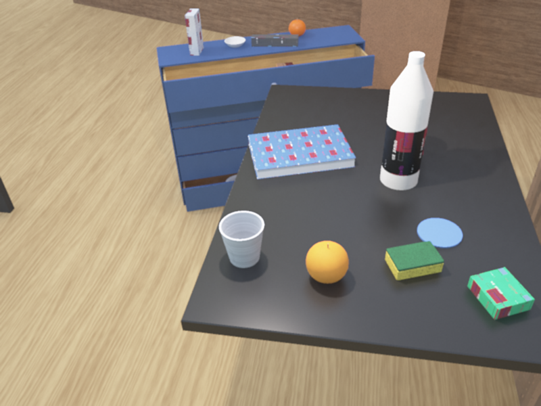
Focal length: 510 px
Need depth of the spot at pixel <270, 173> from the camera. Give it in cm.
roughly 124.7 centimeters
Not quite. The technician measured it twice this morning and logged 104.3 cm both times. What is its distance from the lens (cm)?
104.3 centimeters
